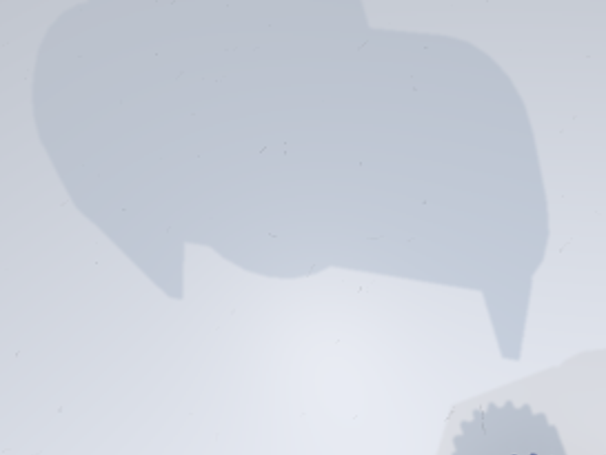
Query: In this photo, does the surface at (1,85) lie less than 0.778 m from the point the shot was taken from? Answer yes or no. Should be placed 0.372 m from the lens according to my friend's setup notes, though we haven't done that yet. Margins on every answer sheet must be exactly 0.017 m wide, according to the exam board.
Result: Yes.
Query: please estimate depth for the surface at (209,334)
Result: About 0.327 m.
